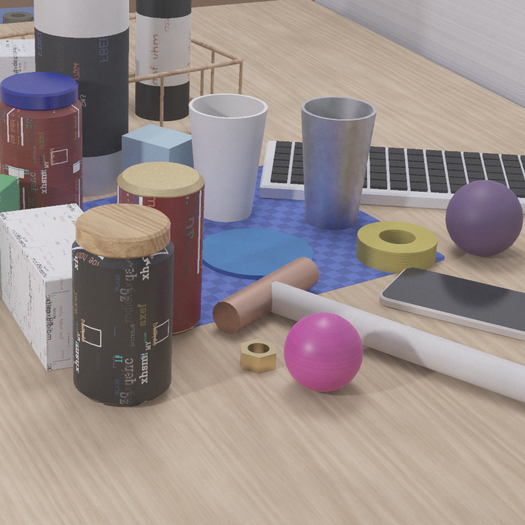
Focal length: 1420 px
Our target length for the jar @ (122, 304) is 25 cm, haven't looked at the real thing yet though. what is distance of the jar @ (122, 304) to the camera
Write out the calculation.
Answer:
Physical span ≈ 14.1 cm
Edge pixels: (122, 203), (122, 406)
Span in the image = 406 - 203 = 203 px
Distance from the camera = focal length · physical span / span in the image = 1420 · 14.1 / 203 = 98.6 cm
